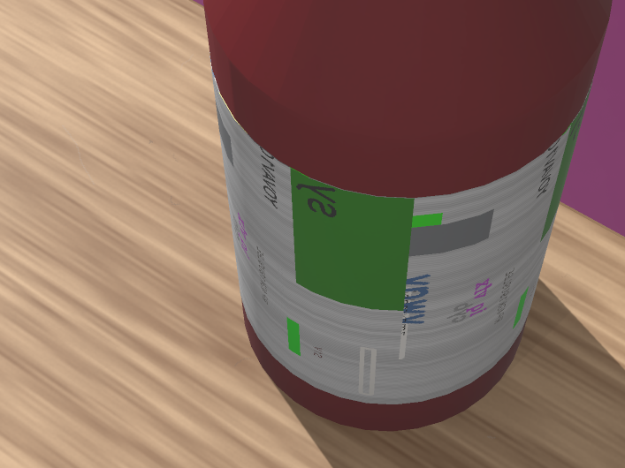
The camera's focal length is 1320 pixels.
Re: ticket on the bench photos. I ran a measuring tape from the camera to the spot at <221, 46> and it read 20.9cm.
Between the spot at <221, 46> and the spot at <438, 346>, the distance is 8.5cm.
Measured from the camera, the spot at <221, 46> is 20.9cm away.
